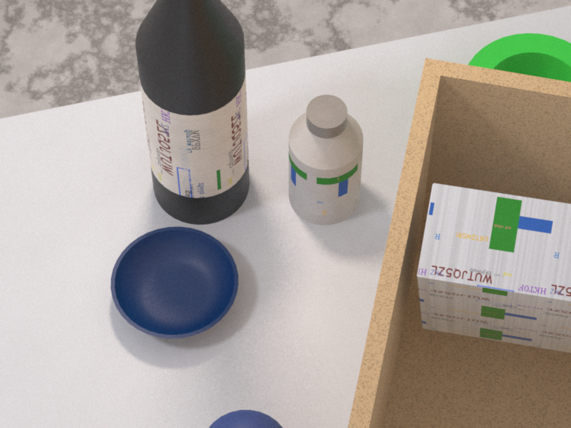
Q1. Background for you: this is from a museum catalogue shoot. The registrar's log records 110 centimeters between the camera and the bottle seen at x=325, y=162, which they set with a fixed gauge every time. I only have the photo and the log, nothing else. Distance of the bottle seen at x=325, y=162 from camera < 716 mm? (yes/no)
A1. no

